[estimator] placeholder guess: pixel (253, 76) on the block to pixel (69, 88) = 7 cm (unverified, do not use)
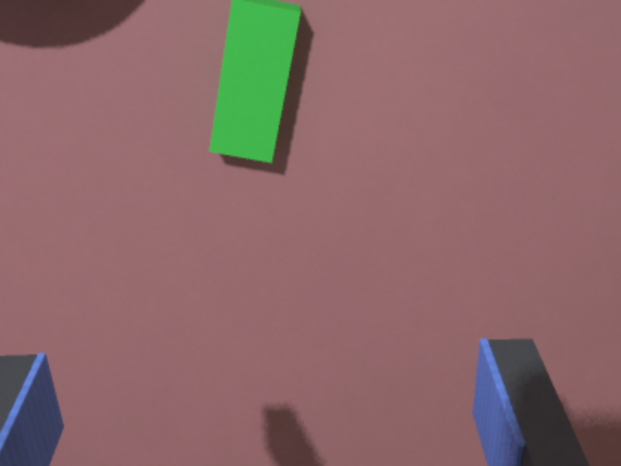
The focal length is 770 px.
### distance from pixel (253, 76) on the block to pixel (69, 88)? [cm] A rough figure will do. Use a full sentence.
The direct distance between pixel (253, 76) on the block and pixel (69, 88) works out to 6 cm.

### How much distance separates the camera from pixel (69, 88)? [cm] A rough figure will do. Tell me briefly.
The camera is separated from pixel (69, 88) by 25 cm.

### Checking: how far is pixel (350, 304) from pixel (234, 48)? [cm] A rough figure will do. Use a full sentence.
A string stretched from pixel (350, 304) to pixel (234, 48) would measure 11 cm.

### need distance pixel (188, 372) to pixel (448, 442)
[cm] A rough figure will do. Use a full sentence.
A straight line from pixel (188, 372) to pixel (448, 442) would be 11 cm long.

